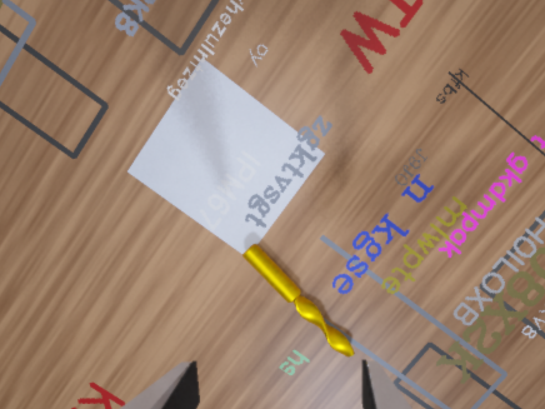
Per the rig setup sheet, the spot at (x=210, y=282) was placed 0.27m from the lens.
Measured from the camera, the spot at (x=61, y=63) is 0.268m away.
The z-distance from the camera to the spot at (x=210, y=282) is 0.27m.
